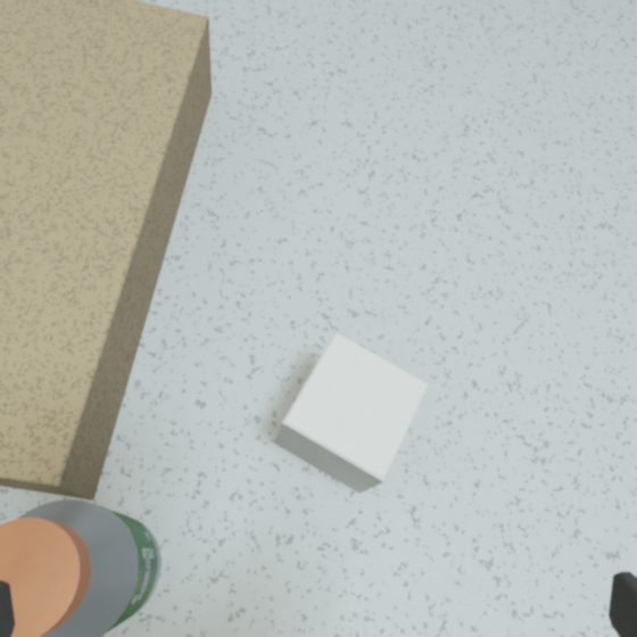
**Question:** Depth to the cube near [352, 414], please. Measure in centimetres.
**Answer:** 23.9

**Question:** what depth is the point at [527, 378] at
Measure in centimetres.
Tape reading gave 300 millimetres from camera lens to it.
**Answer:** 30

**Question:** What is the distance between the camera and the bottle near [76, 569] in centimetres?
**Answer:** 13.7

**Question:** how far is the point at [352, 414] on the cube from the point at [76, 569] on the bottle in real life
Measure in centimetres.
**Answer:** 12

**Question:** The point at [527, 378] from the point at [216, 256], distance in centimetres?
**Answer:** 18.4

